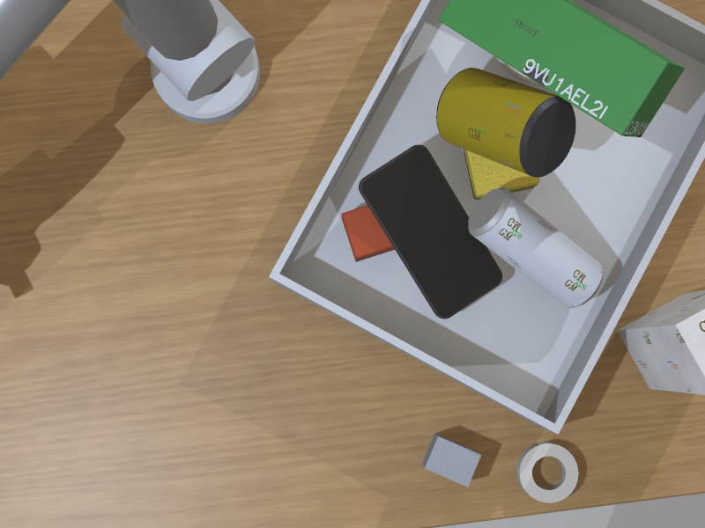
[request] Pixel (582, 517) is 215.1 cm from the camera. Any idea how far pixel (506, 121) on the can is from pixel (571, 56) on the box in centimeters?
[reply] About 9.1 cm
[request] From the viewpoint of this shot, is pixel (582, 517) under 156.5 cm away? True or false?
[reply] False
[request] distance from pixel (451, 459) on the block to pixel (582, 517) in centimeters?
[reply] About 93.2 cm
